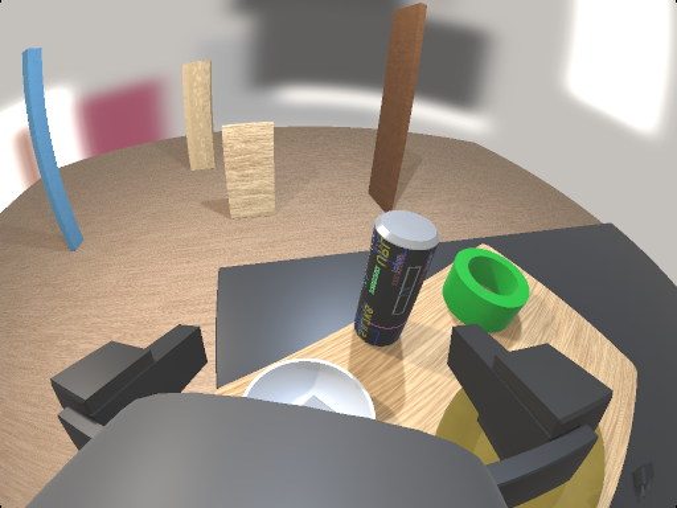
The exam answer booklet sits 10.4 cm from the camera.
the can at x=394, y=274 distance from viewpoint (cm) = 19.6
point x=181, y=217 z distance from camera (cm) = 151.7
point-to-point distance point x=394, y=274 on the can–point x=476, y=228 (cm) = 185.3
